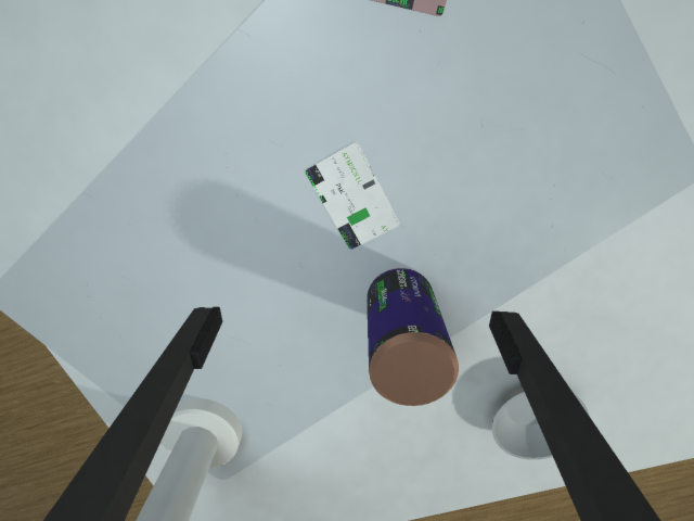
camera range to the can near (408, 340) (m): 0.29
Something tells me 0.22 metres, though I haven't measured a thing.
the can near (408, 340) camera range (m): 0.29
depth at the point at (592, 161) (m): 0.35
